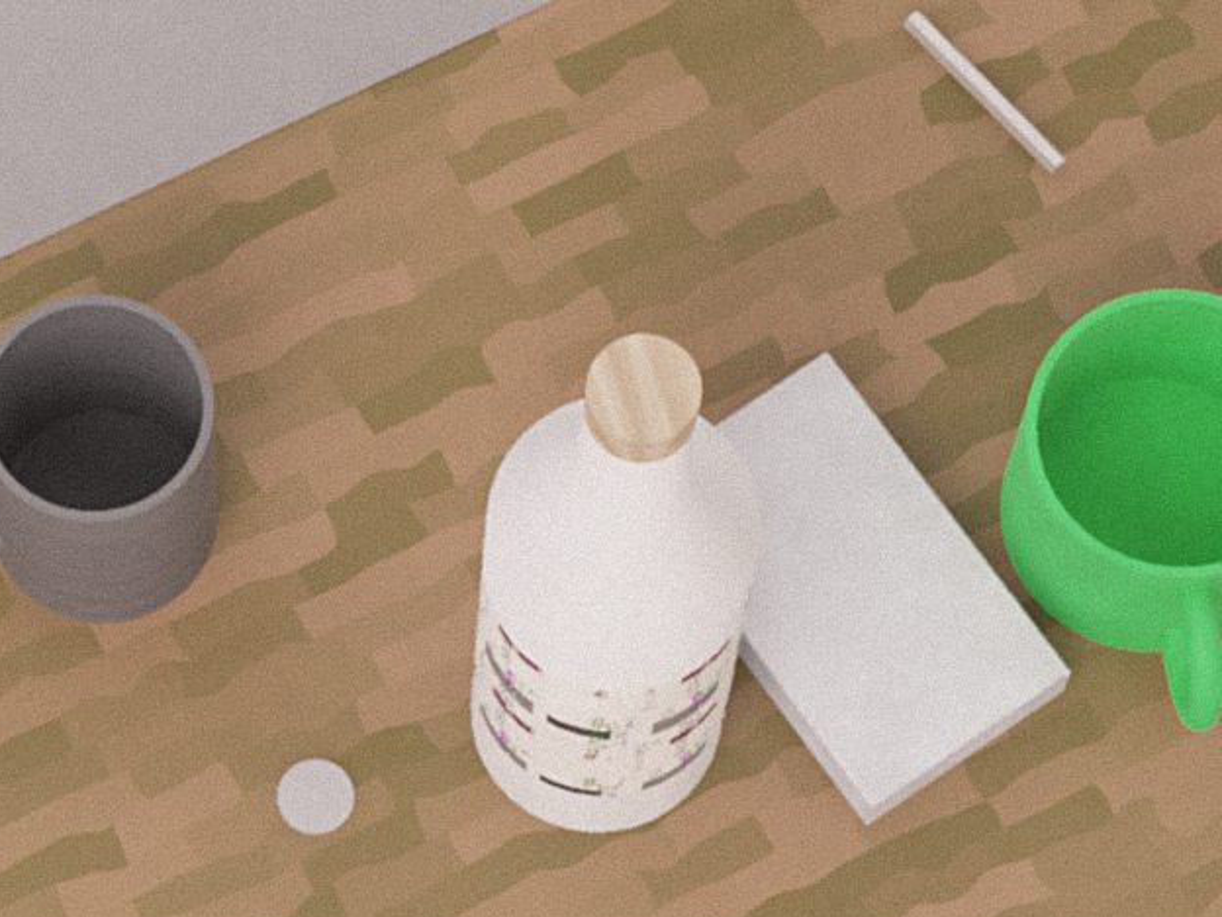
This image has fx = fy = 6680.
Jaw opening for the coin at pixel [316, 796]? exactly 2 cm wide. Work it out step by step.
True size ≈ 2.0 cm, as given
Answer: 2.0 cm
